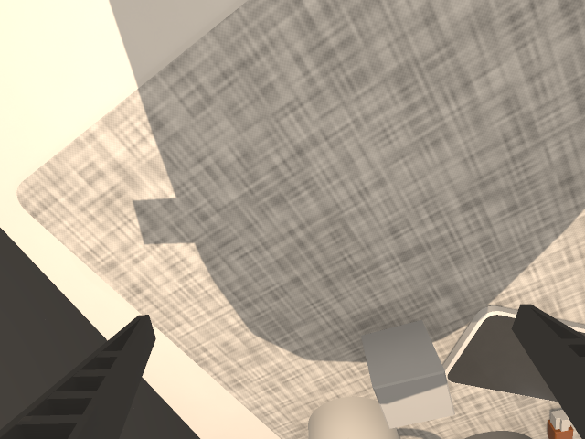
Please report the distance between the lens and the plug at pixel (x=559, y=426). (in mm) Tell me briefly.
I'd estimate 293 mm.
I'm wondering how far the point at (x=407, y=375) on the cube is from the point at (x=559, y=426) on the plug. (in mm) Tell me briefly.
It's about 184 mm.
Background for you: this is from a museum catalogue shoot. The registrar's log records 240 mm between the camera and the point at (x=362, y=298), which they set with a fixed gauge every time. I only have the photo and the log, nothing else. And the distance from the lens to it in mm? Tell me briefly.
You said it's 240 mm.
